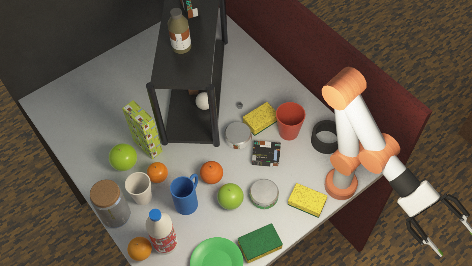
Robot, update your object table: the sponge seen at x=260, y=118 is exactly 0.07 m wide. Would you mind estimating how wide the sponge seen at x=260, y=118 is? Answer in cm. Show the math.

True size ~ 7.0 cm (as stated)
There's nothing to calculate: the width is 7.0 cm.
